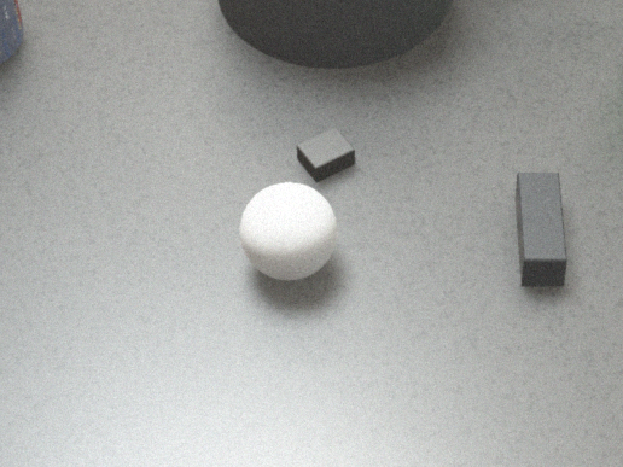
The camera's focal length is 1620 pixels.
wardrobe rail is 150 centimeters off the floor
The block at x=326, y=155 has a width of 3.8 centimeters.
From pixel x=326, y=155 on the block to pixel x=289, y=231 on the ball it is 11.5 centimeters.
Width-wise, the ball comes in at 6.4 centimeters.
